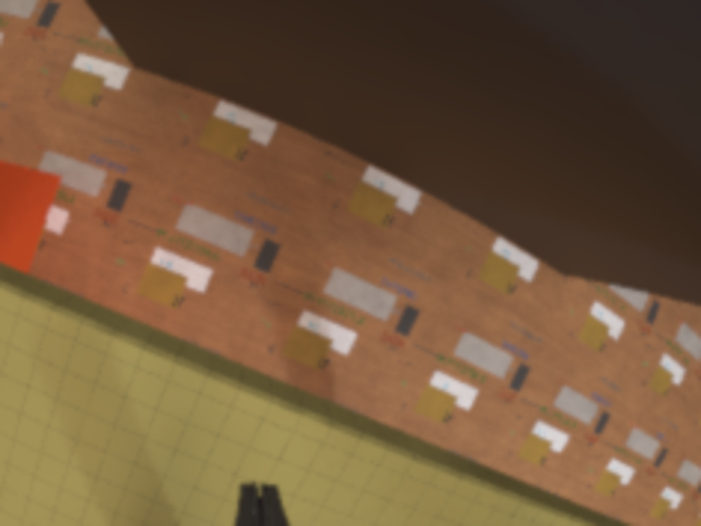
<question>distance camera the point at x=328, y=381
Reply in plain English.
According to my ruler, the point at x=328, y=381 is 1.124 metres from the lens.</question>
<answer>In camera coordinates, the point at x=328, y=381 has a depth of 1.124 metres.</answer>
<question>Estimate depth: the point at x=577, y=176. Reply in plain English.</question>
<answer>The point at x=577, y=176 has a depth from the camera of 0.608 metres.</answer>
